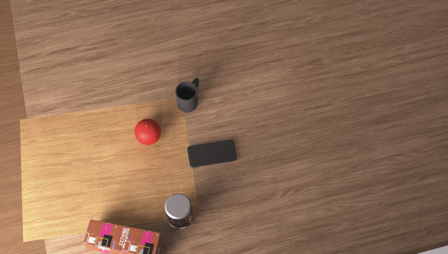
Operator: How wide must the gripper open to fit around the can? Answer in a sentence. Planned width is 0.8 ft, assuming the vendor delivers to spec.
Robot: That'd be about 0.2 ft.
